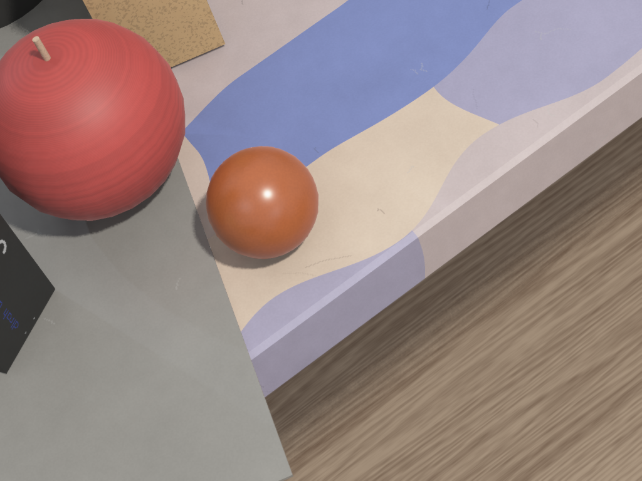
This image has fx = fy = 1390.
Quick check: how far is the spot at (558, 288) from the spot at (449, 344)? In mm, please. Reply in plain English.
Straight-line distance, the spot at (558, 288) to the spot at (449, 344): 109 mm.
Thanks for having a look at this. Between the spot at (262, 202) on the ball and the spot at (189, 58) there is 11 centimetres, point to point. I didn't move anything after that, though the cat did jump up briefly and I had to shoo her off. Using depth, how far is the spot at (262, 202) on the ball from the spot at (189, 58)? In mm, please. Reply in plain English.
A string stretched from the spot at (262, 202) on the ball to the spot at (189, 58) would measure 110 mm.
